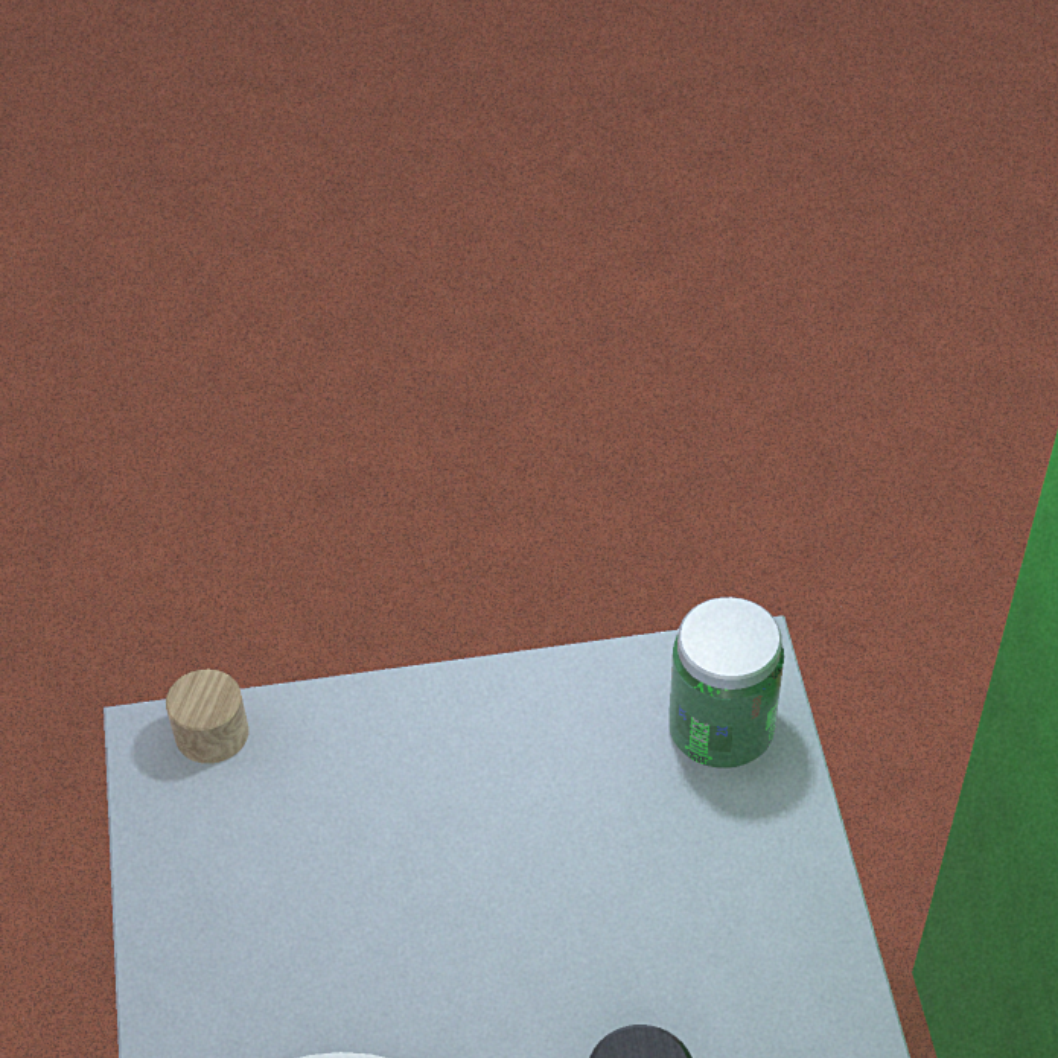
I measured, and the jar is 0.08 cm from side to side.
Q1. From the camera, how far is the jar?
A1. 1.44 m

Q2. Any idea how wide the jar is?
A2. I think there's been a mix-up: it looks like 0.08 m, not 0.08 cm.

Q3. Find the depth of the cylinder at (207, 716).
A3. 1.5 m

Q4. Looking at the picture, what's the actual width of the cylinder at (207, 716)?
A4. 0.05 m

